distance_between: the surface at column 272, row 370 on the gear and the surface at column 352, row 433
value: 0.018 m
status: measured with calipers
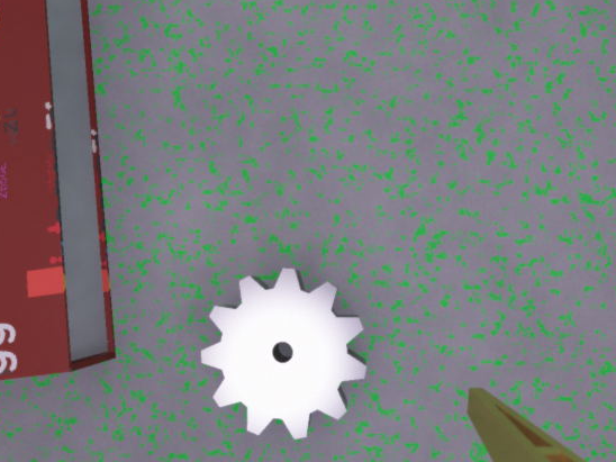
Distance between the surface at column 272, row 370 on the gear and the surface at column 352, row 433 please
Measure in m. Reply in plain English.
A string stretched from the surface at column 272, row 370 on the gear to the surface at column 352, row 433 would measure 0.018 m.
